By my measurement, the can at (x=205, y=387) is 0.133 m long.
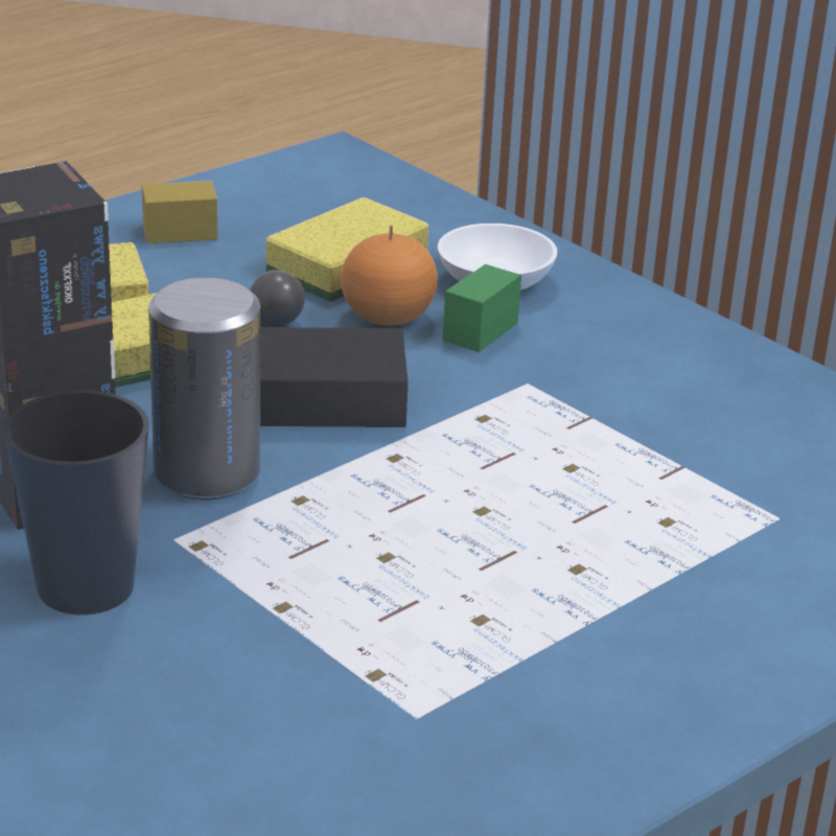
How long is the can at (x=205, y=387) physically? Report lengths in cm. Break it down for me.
True size ≈ 13.3 cm (as stated)
No estimate is needed, so the answer is 13.3 cm.
